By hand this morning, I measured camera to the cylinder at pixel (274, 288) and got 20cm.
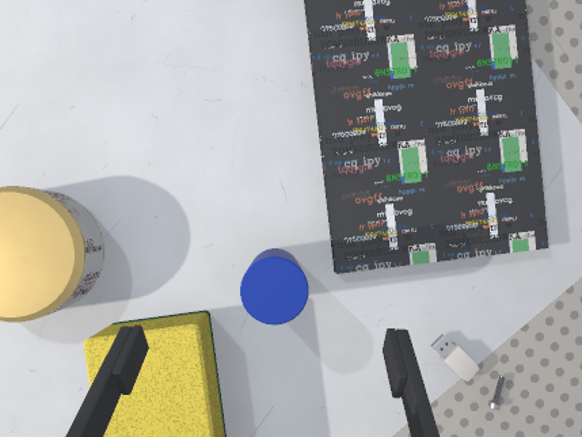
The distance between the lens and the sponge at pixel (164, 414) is 23cm.
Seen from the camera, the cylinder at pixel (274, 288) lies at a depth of 20cm.
